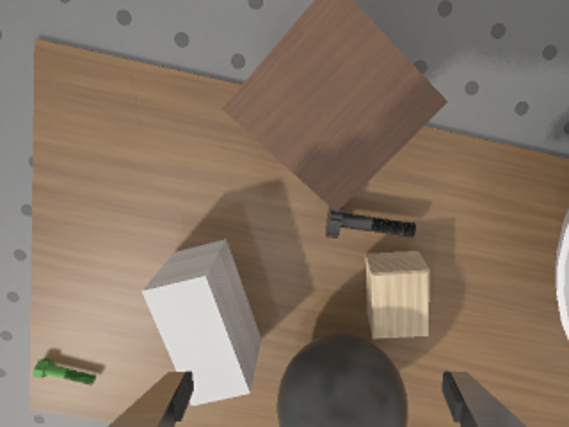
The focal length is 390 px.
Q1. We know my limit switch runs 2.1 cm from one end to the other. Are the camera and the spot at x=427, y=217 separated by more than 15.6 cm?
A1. yes

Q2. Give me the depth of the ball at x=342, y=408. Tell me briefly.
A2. Relative to the camera, the ball at x=342, y=408 sits at a depth of 17.2 cm.

